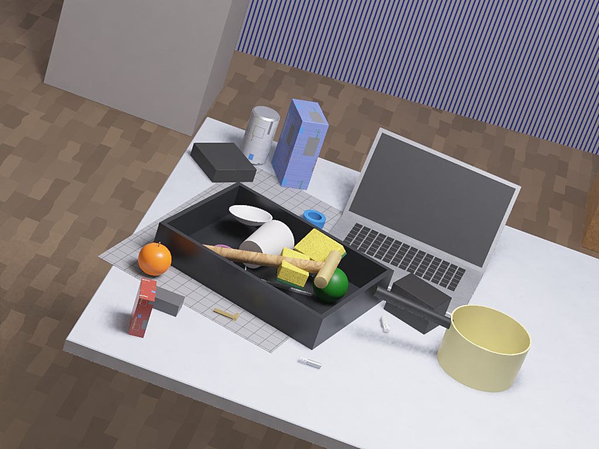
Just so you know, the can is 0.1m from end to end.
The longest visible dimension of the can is 0.1m.
